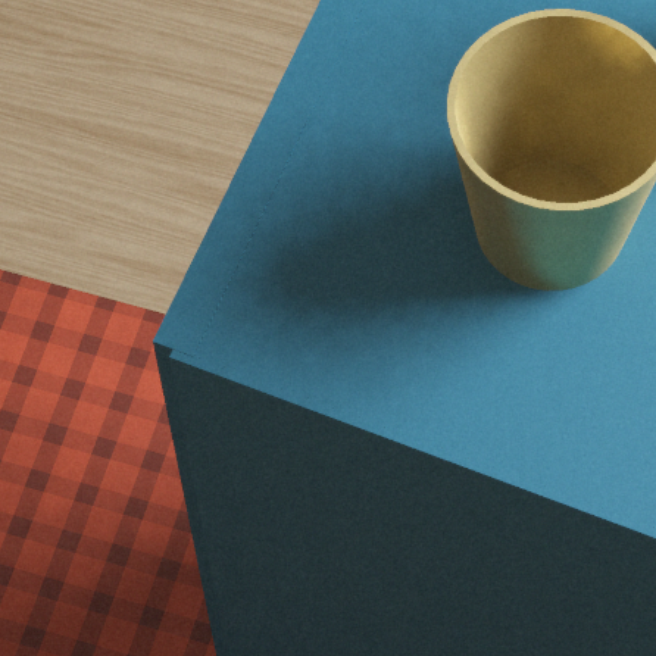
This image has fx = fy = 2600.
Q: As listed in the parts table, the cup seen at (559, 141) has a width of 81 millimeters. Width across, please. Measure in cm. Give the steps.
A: Physical size = 8.1 cm (given)
So the width is 8.1 cm.
